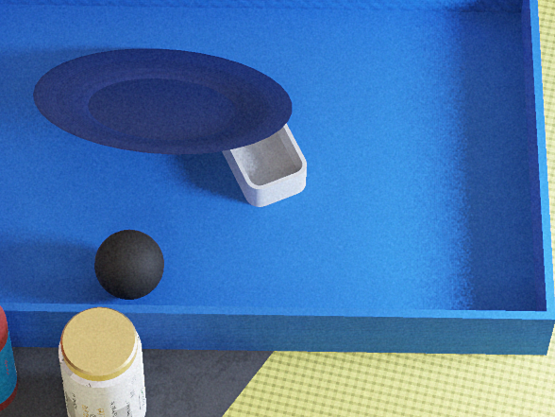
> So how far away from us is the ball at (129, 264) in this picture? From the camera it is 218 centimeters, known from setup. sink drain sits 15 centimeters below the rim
218 centimeters.
